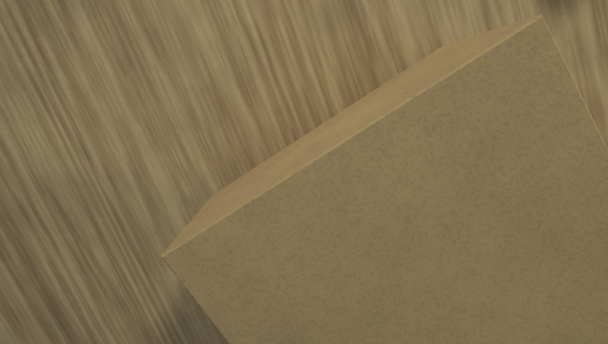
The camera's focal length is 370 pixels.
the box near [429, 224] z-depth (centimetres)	14.2
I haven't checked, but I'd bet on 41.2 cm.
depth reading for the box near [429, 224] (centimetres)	14.2
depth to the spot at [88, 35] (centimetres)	21.4
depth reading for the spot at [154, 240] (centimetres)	24.2
